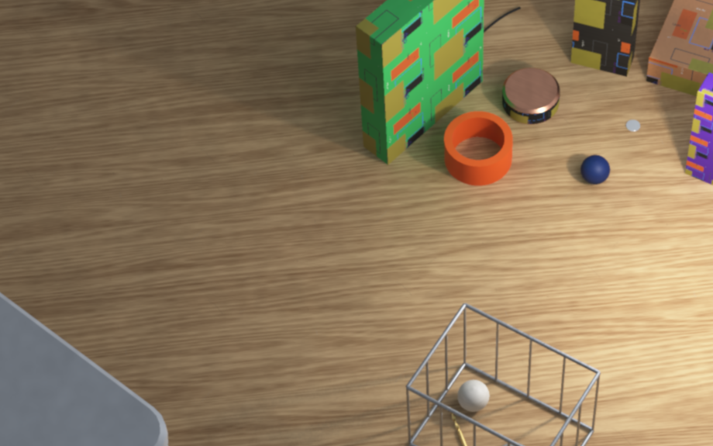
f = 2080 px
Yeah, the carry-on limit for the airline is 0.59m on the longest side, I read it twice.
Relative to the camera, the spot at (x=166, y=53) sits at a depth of 3.17m.
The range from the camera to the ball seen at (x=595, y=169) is 2.97m.
